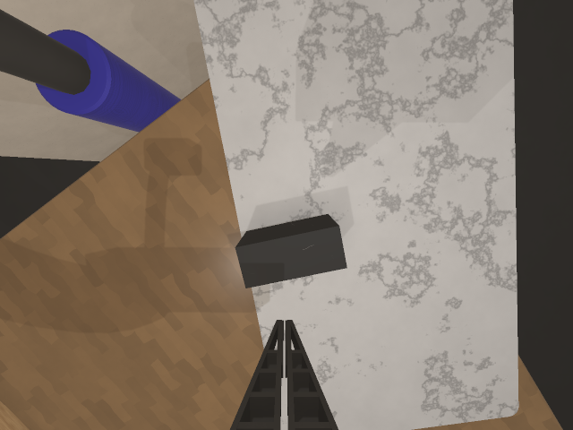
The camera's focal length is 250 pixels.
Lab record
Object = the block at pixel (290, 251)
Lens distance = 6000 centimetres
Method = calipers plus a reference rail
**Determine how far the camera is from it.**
Roughly 26.4 centimetres. The 6000 centimetres figure must have the wrong number or unit.

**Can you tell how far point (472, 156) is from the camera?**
Roughly 31.9 centimetres

